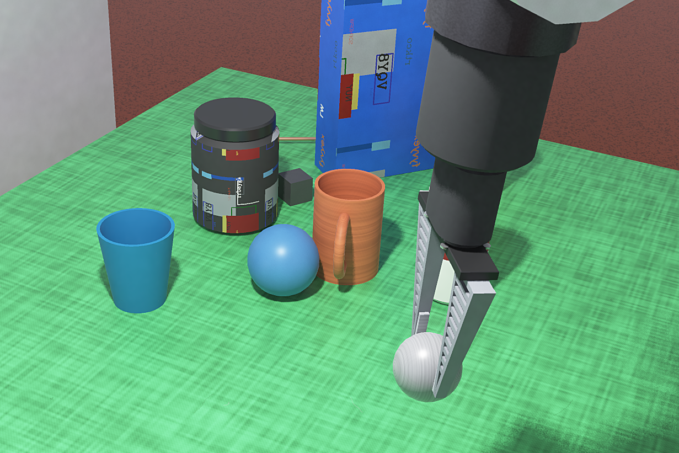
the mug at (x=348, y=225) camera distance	0.917m
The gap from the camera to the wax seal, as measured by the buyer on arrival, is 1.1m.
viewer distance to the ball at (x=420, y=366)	0.593m
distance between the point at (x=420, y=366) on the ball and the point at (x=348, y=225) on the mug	0.338m
